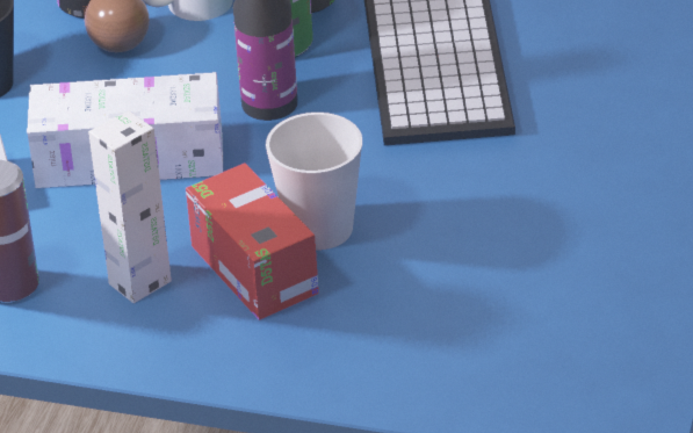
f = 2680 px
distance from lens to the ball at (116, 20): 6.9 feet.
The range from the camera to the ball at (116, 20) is 6.9 feet.
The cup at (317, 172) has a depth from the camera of 6.2 feet.
